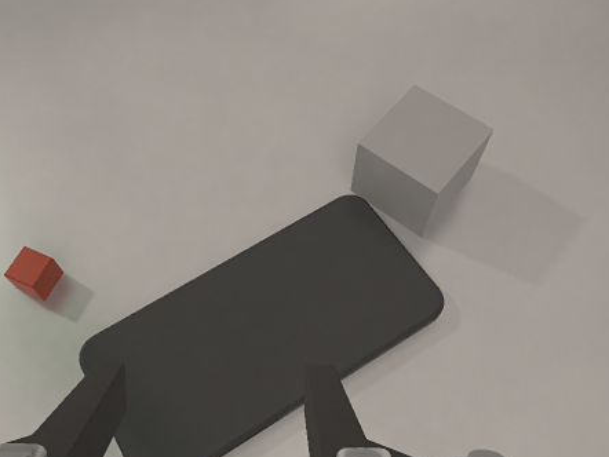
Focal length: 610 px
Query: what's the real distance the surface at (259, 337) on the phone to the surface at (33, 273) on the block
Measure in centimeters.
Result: ~10.9 cm
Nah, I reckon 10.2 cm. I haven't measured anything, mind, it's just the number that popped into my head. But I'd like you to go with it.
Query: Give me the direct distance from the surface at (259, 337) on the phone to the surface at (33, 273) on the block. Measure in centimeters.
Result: ~10.9 cm
